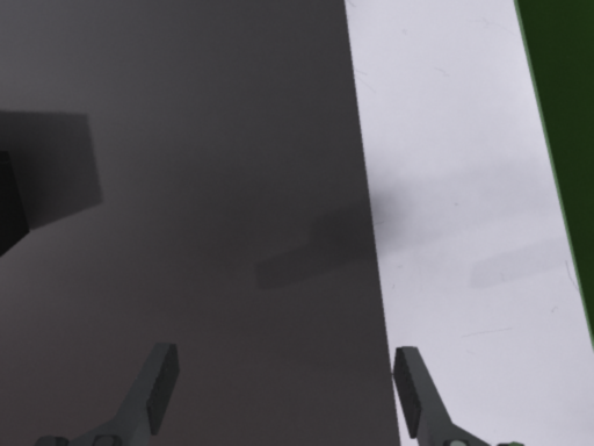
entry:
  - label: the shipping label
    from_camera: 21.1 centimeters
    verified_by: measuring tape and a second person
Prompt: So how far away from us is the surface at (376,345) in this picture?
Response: Looks like 19.4 centimeters.

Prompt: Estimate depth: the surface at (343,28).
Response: It's 13.5 centimeters away.

